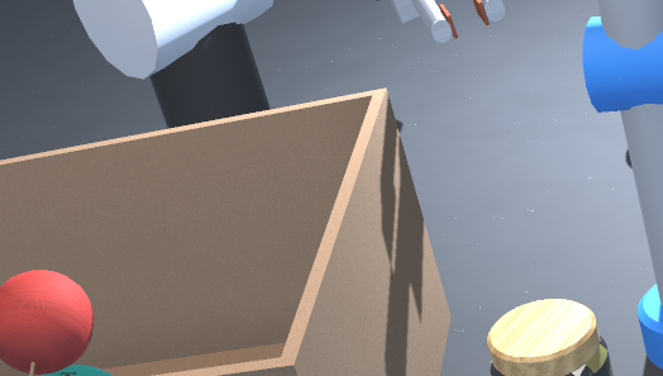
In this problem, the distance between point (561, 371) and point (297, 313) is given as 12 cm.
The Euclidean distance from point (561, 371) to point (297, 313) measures 12 cm.
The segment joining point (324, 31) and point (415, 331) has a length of 61.5 cm.
